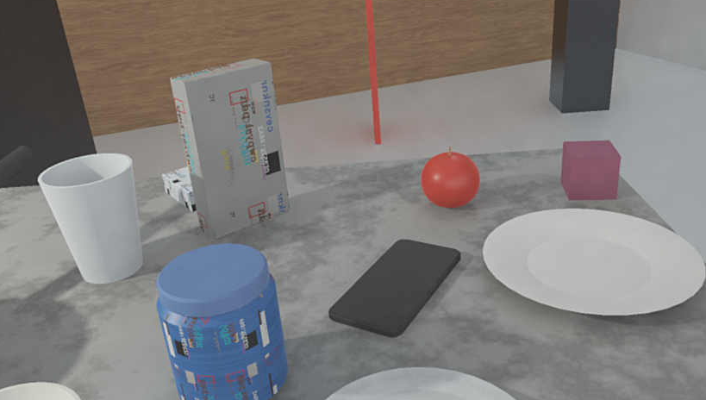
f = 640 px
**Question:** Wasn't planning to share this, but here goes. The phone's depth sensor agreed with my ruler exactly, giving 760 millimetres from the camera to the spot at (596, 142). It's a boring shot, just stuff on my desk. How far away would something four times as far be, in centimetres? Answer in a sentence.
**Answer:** Going by the figure you gave, it's 304 cm.

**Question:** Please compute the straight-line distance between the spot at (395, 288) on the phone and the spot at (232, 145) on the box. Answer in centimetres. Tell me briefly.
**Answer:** Straight line: 25.1 cm.

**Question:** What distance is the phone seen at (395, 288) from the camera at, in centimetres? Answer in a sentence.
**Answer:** The camera is 59.1 cm from the phone seen at (395, 288).

